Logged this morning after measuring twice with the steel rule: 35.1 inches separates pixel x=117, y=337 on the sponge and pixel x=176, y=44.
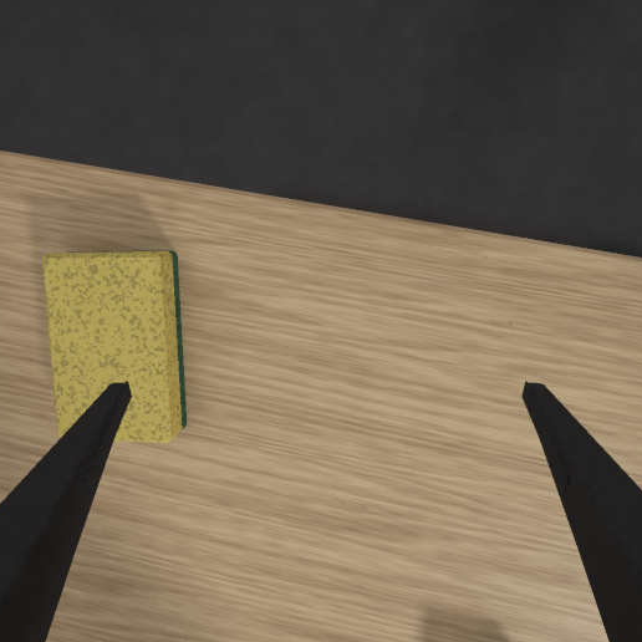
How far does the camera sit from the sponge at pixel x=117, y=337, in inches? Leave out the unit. 9.3
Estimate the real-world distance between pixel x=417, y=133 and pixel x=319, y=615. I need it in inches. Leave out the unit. 32.3
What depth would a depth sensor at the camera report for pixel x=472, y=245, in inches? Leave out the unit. 9
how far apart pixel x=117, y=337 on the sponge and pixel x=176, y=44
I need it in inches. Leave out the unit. 35.1
